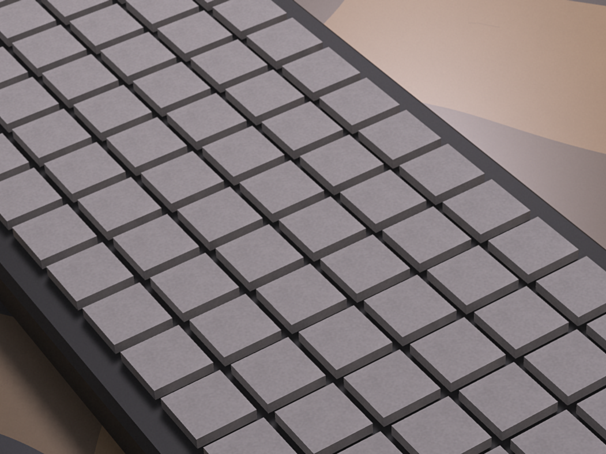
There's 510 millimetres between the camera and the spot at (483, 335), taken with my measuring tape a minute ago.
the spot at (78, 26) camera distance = 636 millimetres
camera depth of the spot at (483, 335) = 510 millimetres
